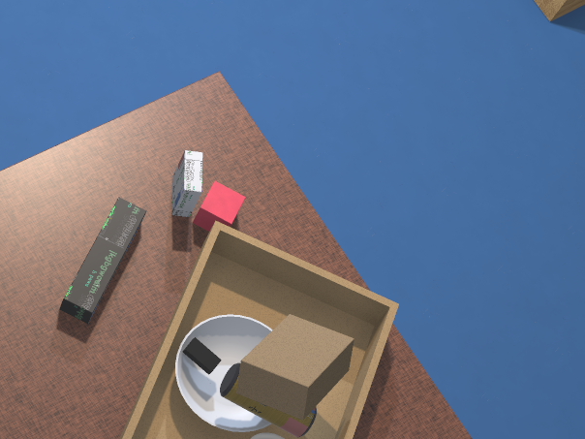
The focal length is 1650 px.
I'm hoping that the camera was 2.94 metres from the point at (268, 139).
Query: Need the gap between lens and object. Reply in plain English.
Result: The camera sees the point at (268, 139) at a depth of 3.72 metres.
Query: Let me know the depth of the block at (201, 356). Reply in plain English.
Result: The camera sees the block at (201, 356) at a depth of 2.36 metres.
